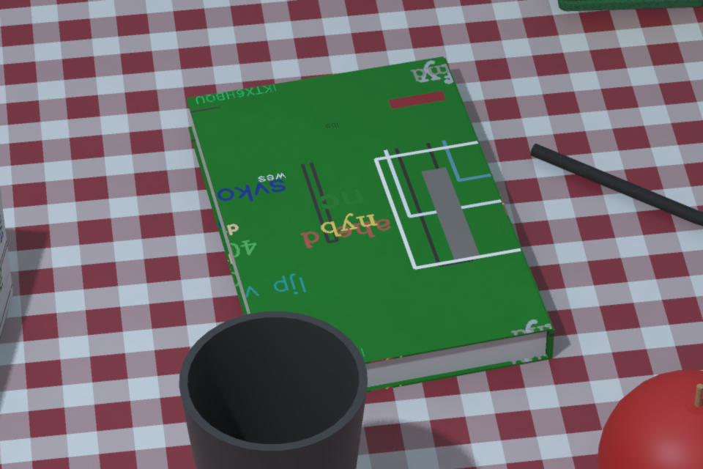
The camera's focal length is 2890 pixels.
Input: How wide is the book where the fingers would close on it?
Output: 0.12 meters
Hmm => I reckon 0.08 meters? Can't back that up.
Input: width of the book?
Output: 0.12 meters
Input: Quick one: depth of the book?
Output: 1.21 meters
